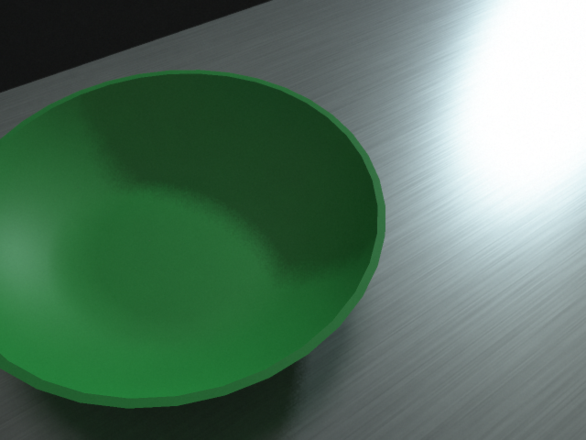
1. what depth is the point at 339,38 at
34.9 cm
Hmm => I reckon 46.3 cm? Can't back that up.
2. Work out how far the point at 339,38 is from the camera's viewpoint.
34.9 cm
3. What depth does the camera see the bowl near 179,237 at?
24.3 cm
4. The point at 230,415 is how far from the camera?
19.9 cm
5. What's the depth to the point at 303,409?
20.2 cm
